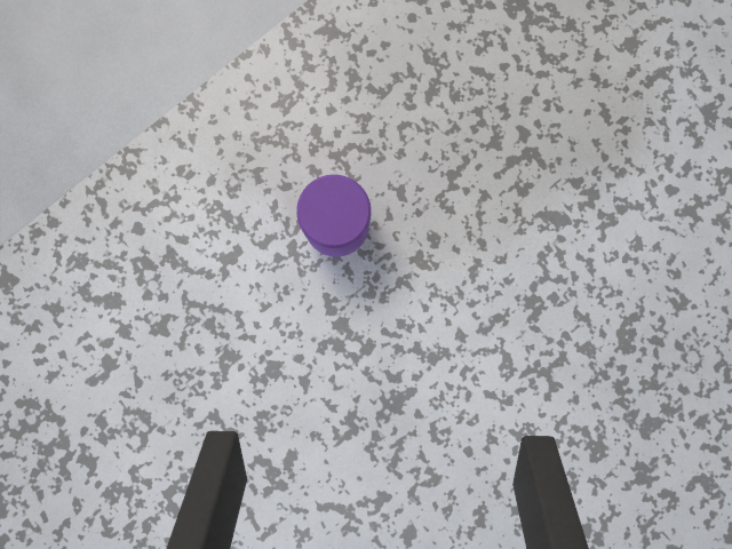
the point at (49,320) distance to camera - 0.215 metres
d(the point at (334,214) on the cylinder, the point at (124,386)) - 0.106 metres
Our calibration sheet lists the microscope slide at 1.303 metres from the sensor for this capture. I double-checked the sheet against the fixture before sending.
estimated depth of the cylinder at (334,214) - 0.189 metres
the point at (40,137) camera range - 0.221 metres
